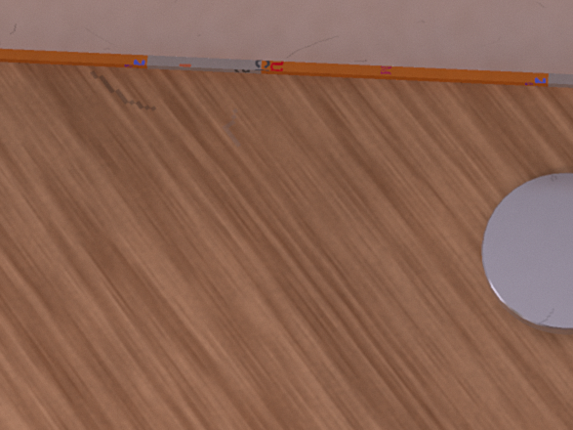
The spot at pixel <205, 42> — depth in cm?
It's 38.8 cm away.
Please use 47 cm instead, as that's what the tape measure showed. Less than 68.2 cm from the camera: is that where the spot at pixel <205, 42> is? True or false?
true
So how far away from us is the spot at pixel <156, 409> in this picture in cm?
It's 45.2 cm away.
